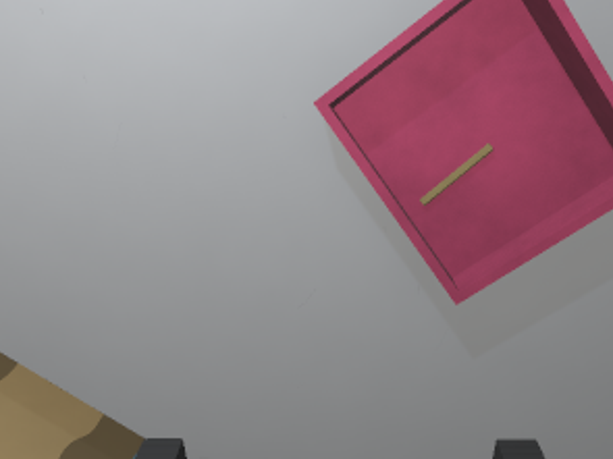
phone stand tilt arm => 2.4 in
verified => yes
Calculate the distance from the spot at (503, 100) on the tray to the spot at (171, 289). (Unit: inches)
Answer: 12.2 in
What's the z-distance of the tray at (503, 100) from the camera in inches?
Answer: 13.5 in
